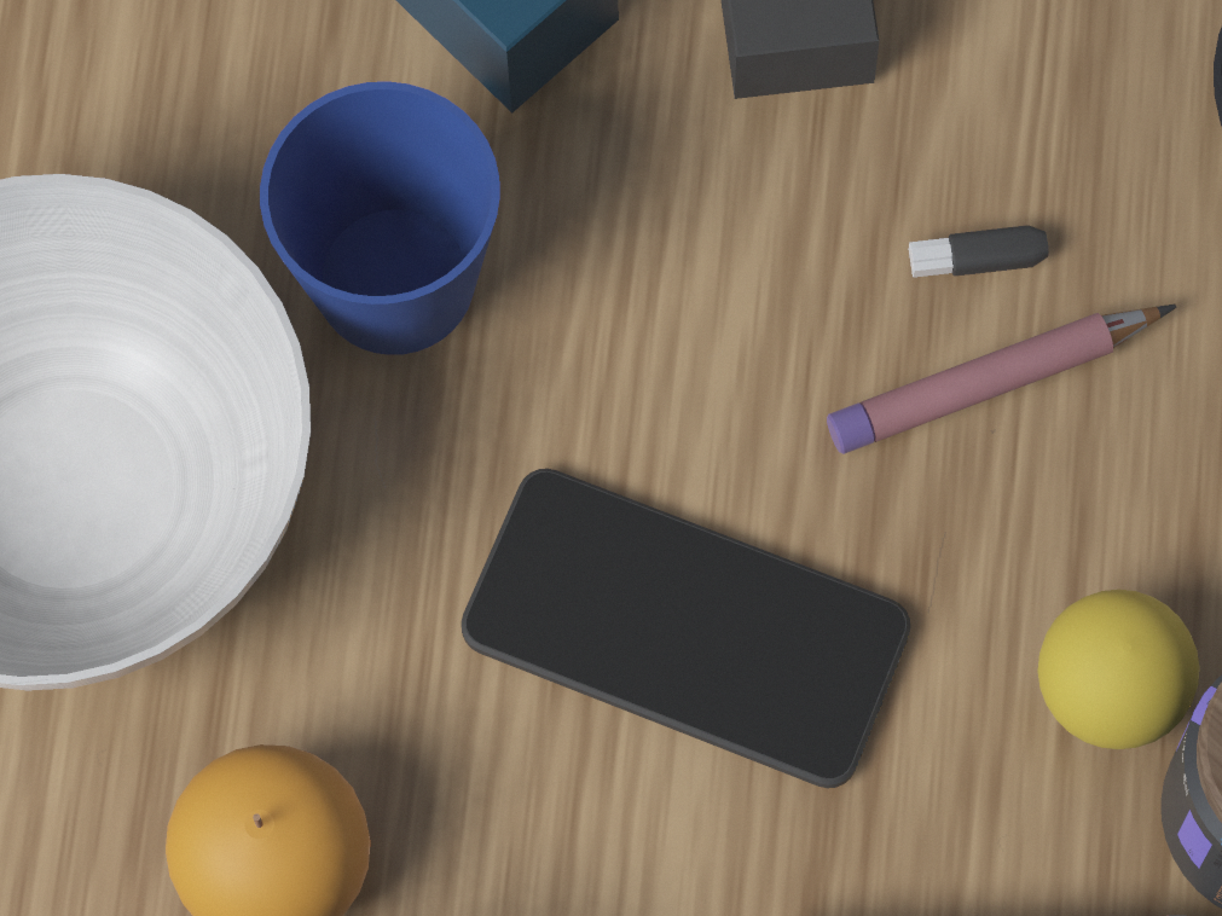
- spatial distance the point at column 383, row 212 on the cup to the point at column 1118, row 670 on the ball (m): 0.33
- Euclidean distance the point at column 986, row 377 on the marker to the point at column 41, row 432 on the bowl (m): 0.35
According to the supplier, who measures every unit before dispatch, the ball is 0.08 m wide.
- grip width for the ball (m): 0.08
